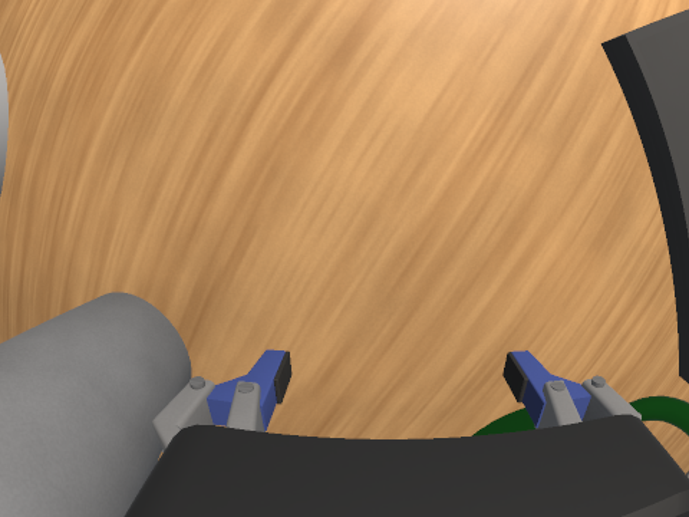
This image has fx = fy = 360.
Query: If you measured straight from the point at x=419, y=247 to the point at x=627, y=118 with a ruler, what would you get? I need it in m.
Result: 0.093 meters
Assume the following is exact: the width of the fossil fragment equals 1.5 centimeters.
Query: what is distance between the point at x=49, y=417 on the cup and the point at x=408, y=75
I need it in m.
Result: 0.128 meters
